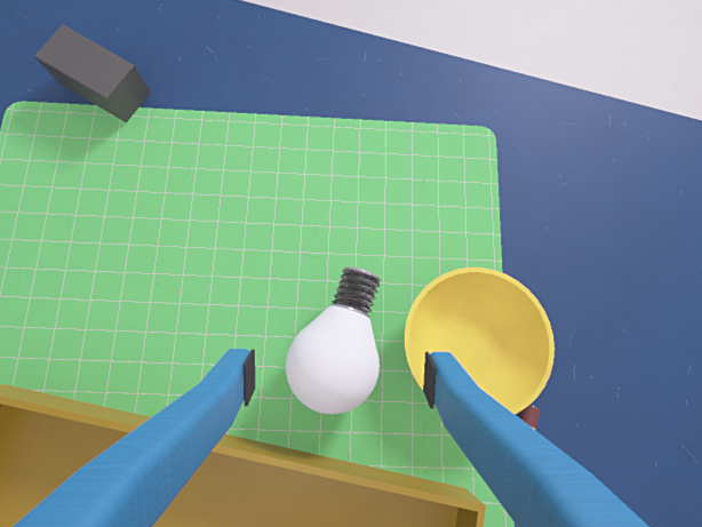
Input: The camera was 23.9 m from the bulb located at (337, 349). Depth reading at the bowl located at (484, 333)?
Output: about 29.5 centimeters
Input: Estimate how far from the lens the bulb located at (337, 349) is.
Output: 23.9 m can't be right. It looks like about 23.9 centimeters.
